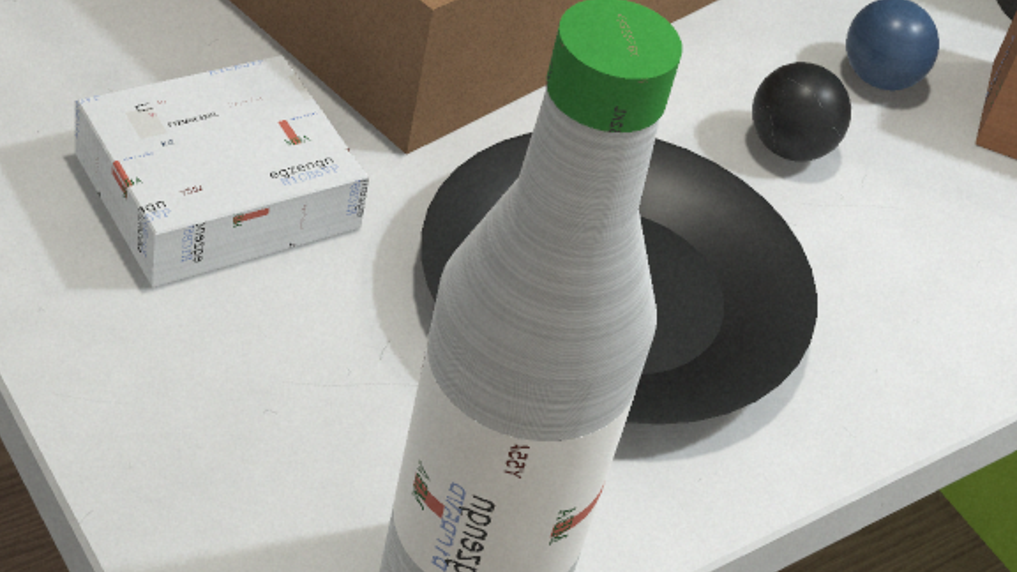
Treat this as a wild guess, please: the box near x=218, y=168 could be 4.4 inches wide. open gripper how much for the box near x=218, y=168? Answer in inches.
about 3.5 inches

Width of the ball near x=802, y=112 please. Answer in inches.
about 1.6 inches

